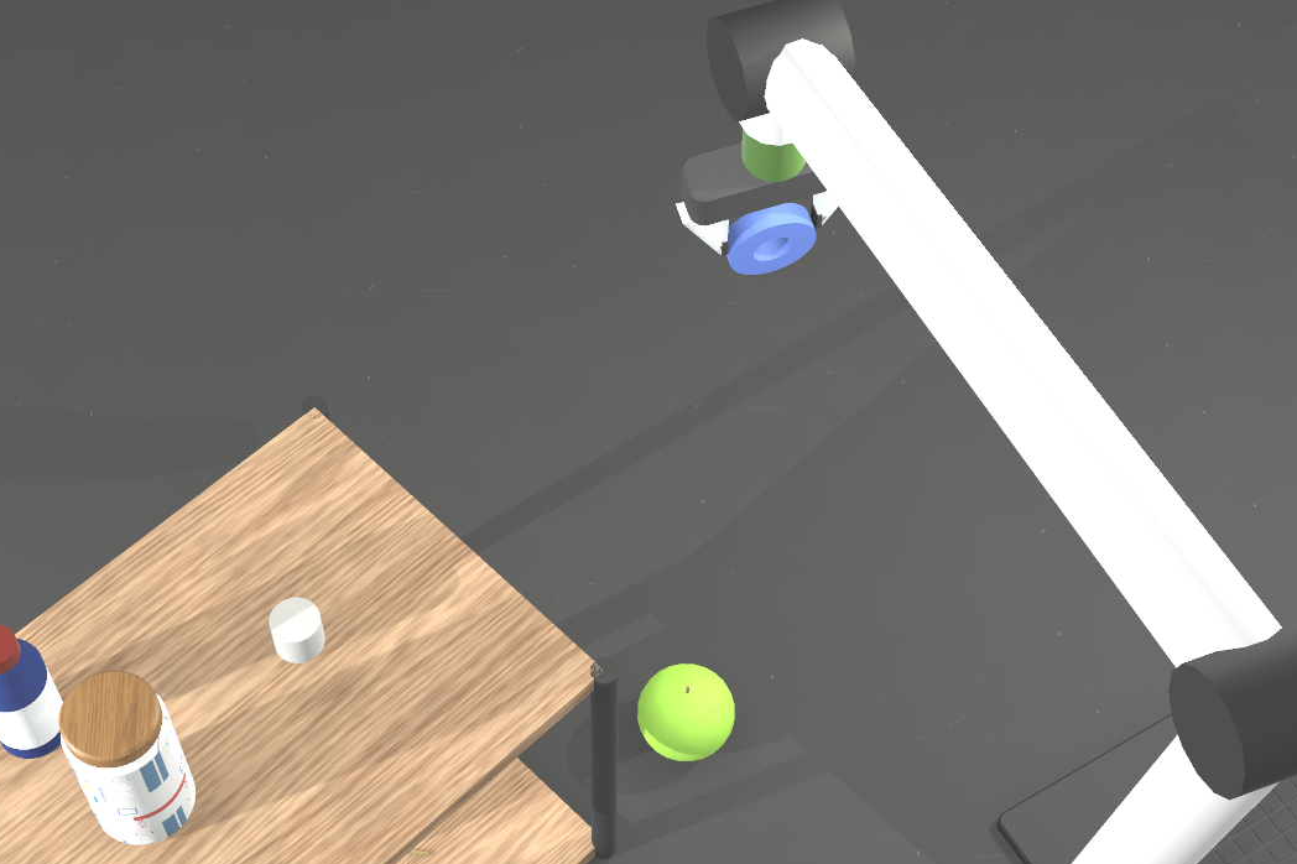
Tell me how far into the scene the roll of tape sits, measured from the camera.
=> around 1.7 m
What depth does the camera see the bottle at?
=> around 1.43 m
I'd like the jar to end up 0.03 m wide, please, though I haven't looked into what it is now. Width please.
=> around 0.06 m
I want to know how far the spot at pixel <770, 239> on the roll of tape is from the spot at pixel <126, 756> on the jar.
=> around 0.65 m
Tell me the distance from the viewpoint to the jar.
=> around 1.36 m
